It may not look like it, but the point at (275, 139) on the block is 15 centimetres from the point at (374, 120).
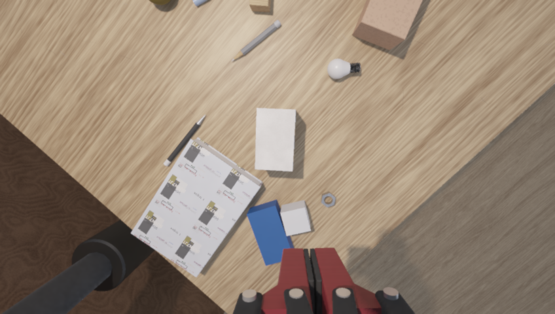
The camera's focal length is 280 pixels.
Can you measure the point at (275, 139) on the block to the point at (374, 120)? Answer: 15 centimetres
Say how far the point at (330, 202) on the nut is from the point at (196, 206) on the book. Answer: 19 centimetres
